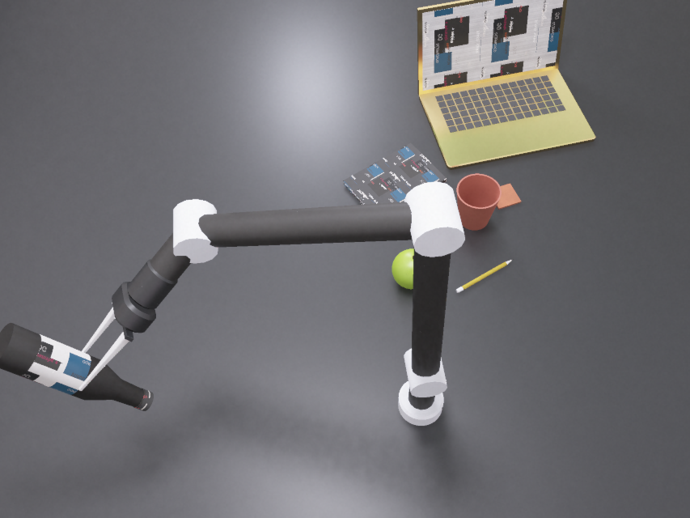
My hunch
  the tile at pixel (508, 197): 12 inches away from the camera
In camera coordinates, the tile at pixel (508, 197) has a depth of 61.5 inches.
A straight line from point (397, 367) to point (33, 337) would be 24.5 inches long.
